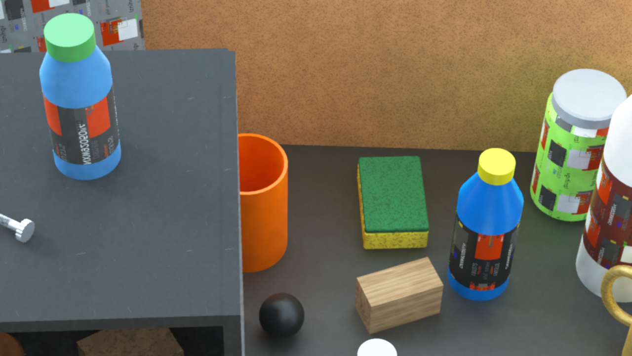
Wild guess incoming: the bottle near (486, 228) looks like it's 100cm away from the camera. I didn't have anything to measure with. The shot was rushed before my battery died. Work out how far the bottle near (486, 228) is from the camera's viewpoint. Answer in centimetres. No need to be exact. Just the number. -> 119
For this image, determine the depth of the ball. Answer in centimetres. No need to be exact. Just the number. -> 121
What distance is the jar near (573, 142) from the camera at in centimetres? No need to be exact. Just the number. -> 125
